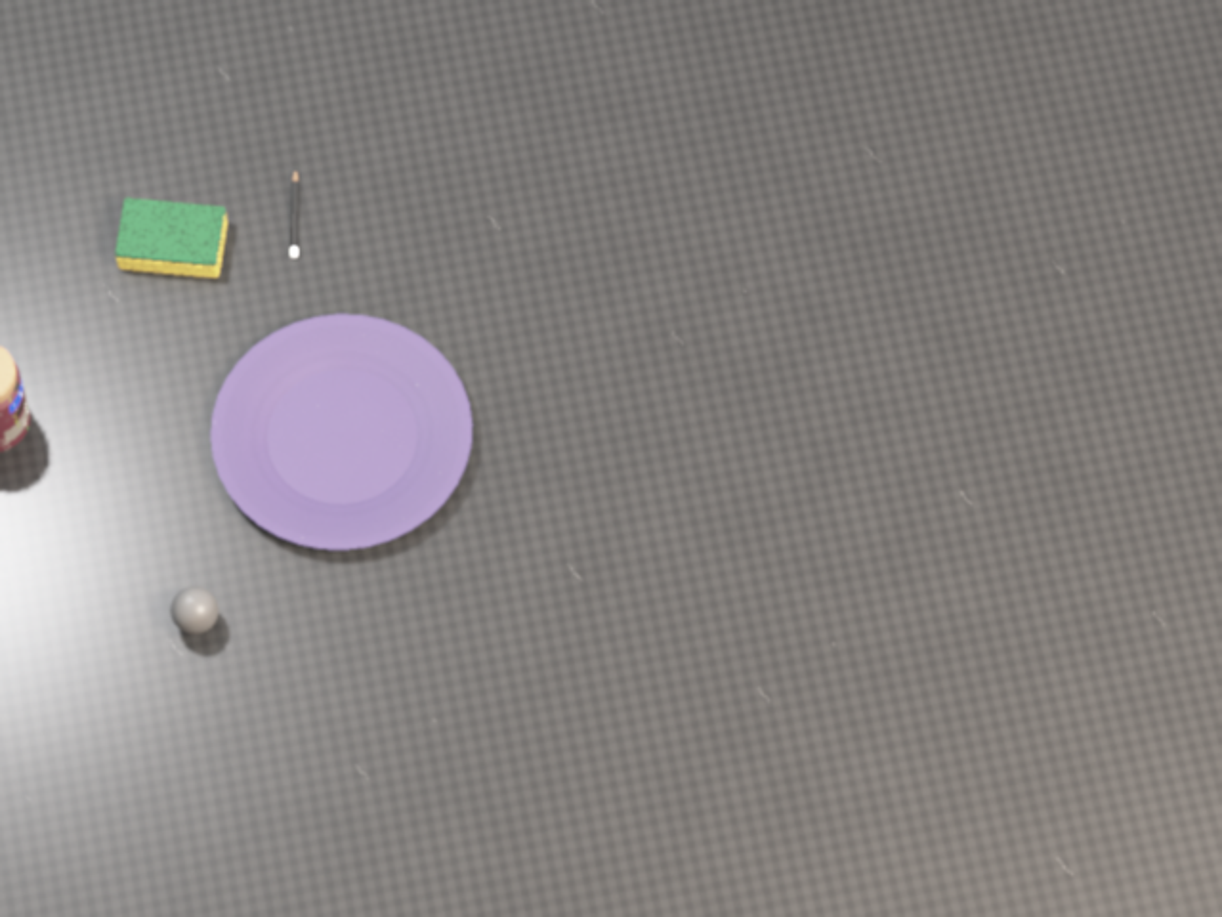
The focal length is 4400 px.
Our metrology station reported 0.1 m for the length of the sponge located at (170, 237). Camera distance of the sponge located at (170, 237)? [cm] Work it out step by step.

Actual size ≈ 10.0 cm (as stated)
Edges: (119, 232), (221, 242)
Apparent size = √((221 - 119)² + (242 - 232)²) = 102 px
Depth = focal length × actual size / apparent size = 4400 × 10.0 / 102 = 431.4 cm
